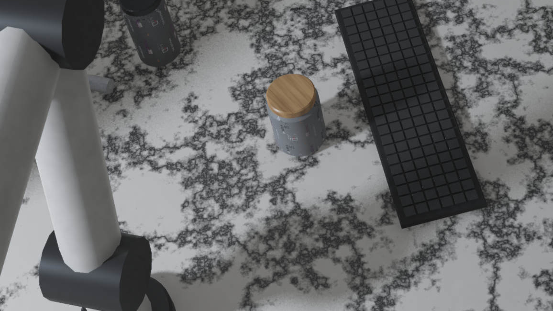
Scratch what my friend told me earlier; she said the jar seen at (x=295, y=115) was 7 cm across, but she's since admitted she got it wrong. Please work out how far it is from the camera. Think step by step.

Real span ≈ 7.8 cm
Opposite edges: (270, 121), (321, 108)
Apparent span = √((321 - 270)² + (121 - 108)²) = 53 px
Focal length ≈ 1150 px
Depth = focal length × real span / apparent span = 1150 × 7.8 / 53 = 169.2 cm
